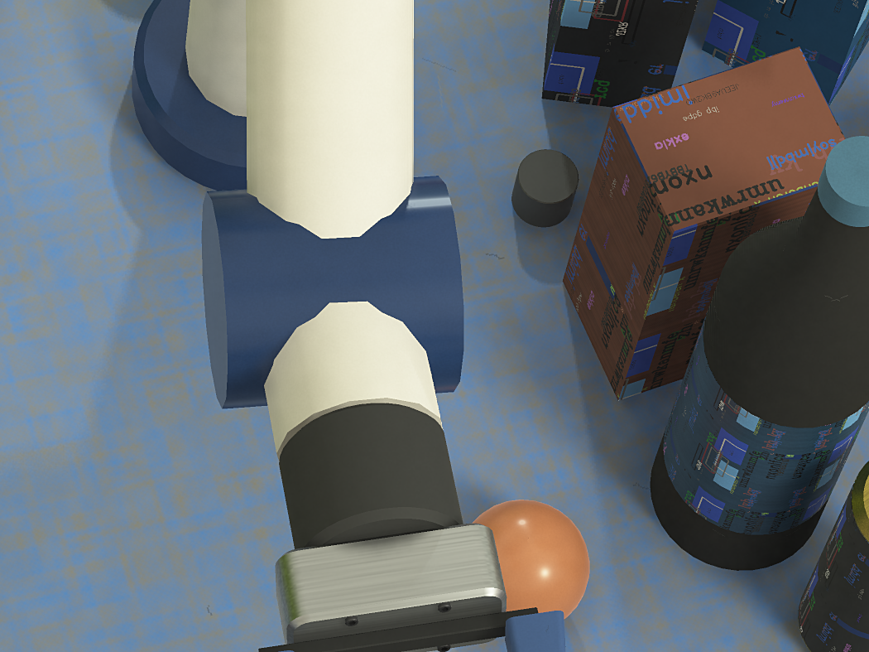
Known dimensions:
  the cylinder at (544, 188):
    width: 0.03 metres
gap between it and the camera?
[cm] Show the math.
True size ≈ 3.0 cm, as given
Opposite edges: (516, 180), (574, 196)
Size in the image = √((574 - 516)² + (196 - 180)²) = 60 px
Focal length ≈ 4560 px
Distance from the camera = focal length · true size / size in the image = 4560 · 3.0 / 60 = 228.0 cm
